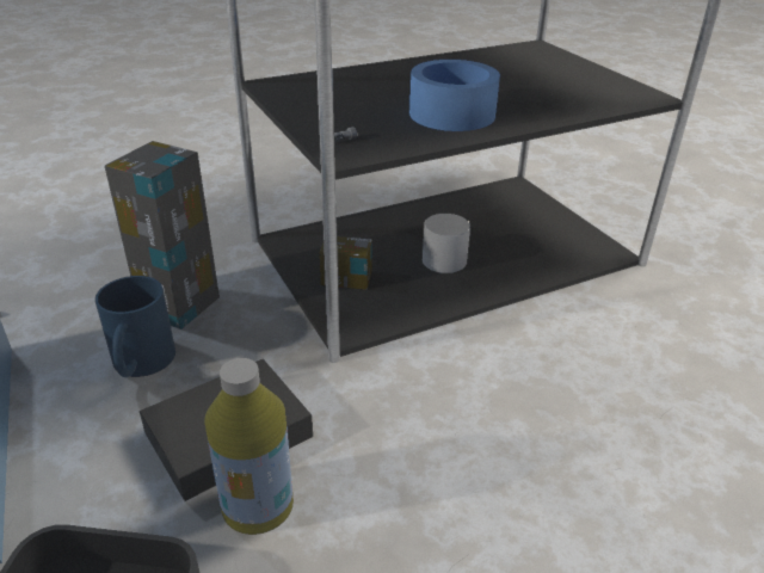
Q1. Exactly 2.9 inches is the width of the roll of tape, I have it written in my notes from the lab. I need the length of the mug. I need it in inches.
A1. 3.5 inches

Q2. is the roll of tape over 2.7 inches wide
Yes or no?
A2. yes

